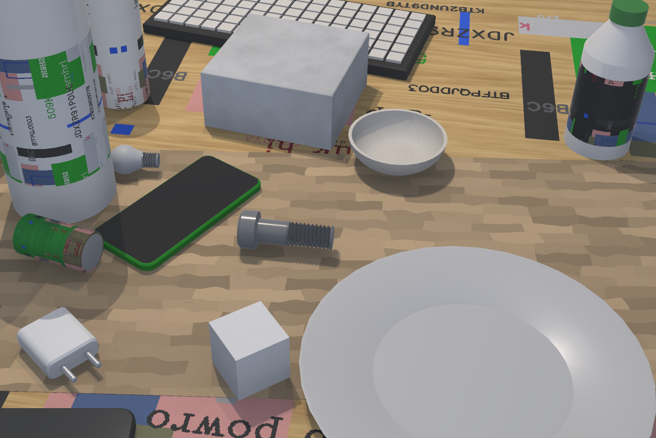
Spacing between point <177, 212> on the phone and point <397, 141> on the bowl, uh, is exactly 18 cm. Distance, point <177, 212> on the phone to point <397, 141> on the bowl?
18 cm

